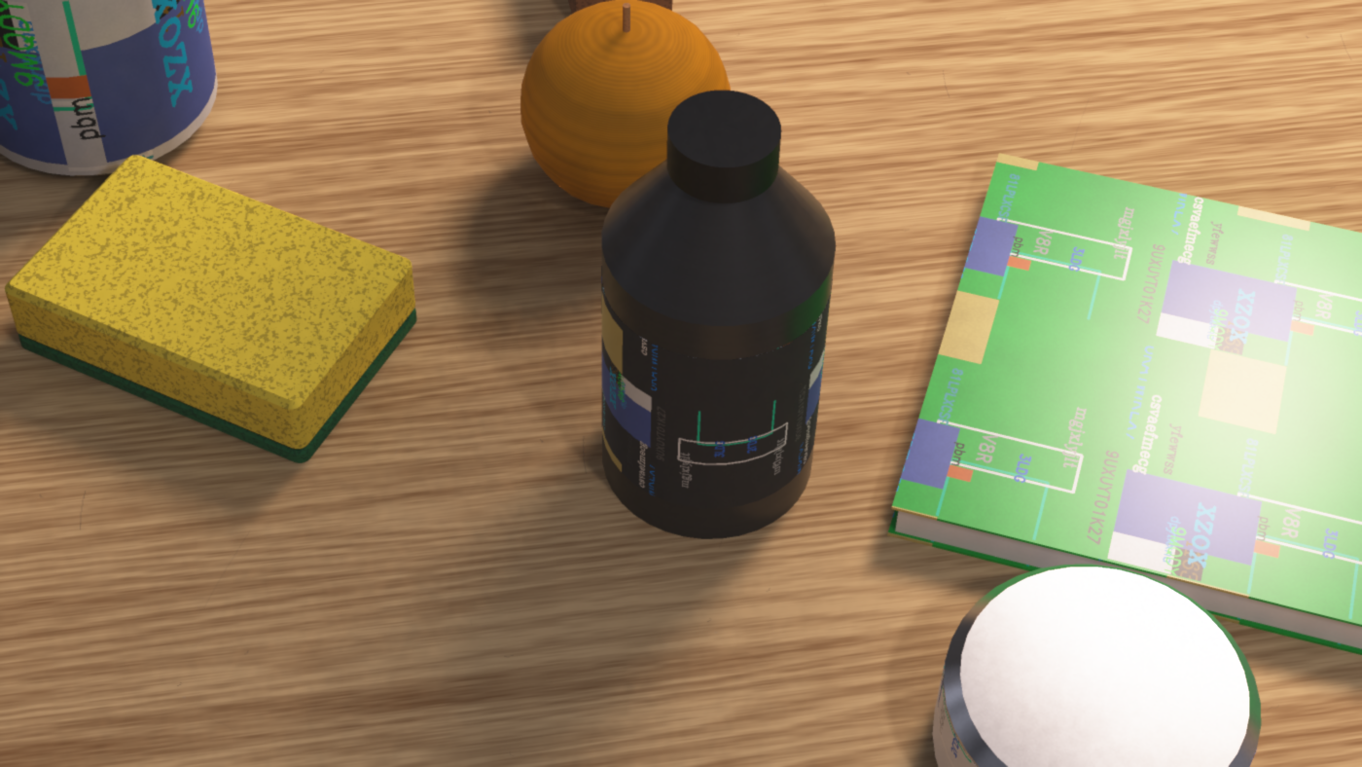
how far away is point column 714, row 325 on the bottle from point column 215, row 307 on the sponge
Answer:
177 mm.
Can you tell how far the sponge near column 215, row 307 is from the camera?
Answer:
684 mm.
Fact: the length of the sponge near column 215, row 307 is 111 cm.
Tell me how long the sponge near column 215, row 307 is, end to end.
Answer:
I think there's been a mix-up: it looks like 111 mm, not 111 cm.
